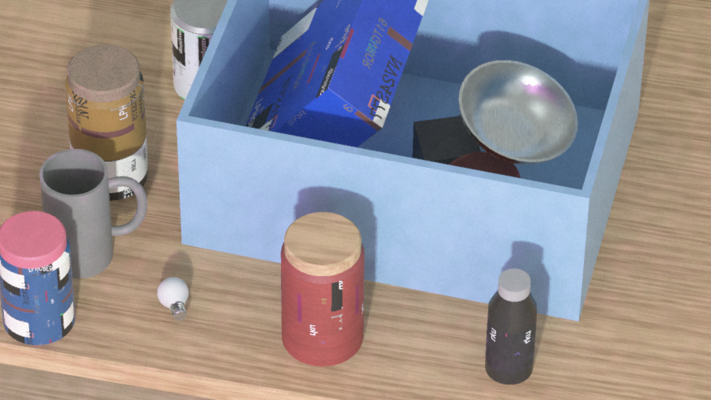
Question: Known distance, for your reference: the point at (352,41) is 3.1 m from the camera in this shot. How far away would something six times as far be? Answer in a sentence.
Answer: It works out to 18.6 m.

